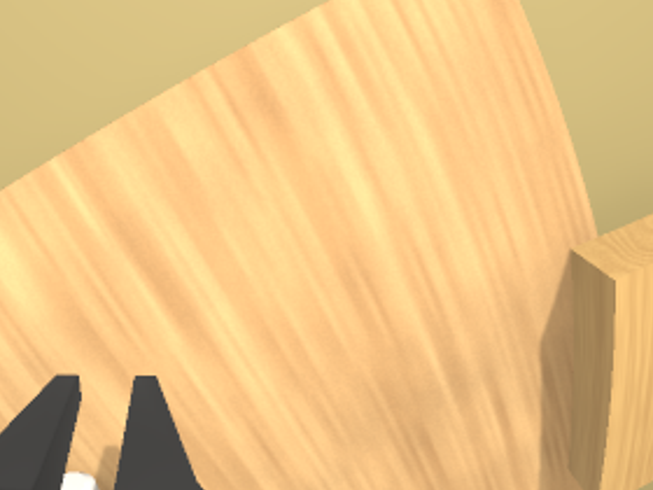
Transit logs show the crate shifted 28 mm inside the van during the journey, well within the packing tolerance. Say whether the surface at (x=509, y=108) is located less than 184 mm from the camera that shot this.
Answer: Yep.
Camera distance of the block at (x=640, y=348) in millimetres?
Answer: 138 mm.
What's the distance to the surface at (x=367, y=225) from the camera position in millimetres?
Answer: 133 mm.
